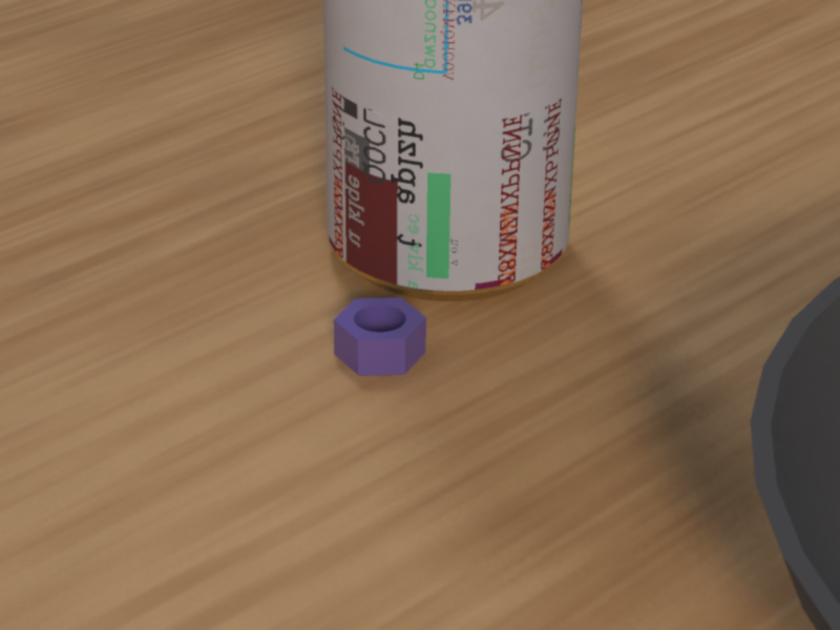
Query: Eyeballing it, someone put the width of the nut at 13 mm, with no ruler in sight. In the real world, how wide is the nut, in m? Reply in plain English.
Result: roughly 0.018 m
